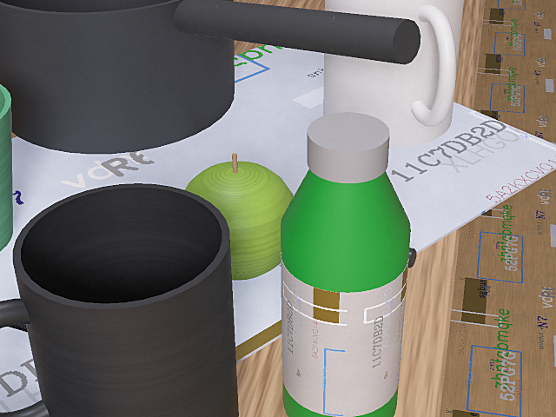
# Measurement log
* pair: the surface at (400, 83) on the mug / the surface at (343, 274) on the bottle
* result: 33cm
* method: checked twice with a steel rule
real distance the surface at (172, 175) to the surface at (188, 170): 1.4cm.
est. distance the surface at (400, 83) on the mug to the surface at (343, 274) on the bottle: 33cm.
